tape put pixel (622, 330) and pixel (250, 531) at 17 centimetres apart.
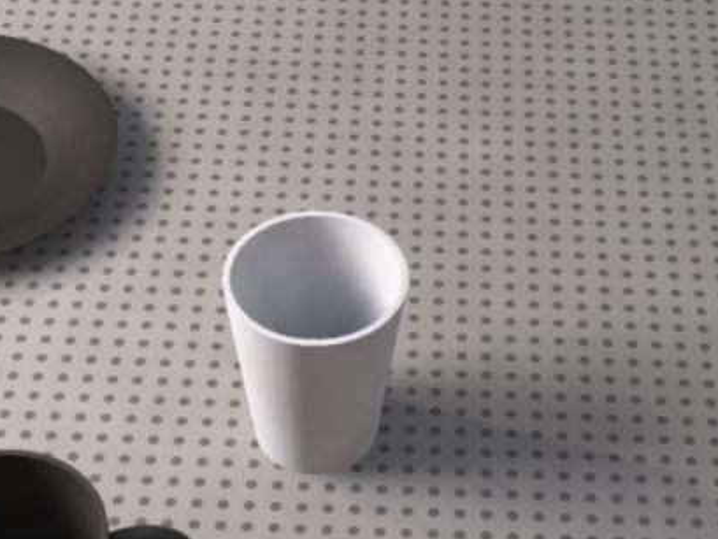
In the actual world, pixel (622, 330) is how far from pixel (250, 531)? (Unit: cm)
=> 17 centimetres
